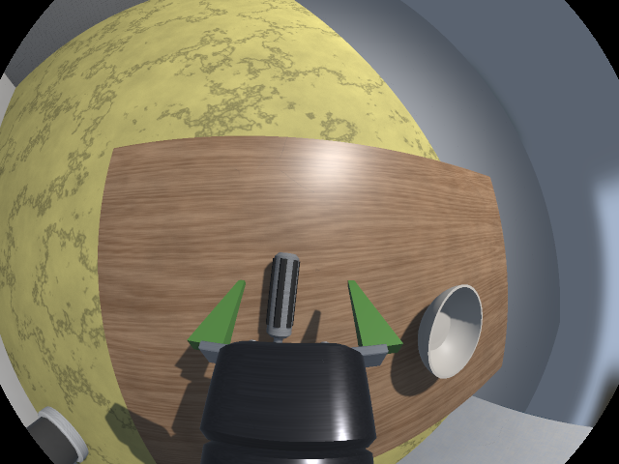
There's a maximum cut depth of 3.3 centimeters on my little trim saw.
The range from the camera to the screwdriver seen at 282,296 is 15.7 centimeters.
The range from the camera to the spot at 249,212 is 18.3 centimeters.
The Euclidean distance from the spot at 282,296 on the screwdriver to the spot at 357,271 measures 8.1 centimeters.
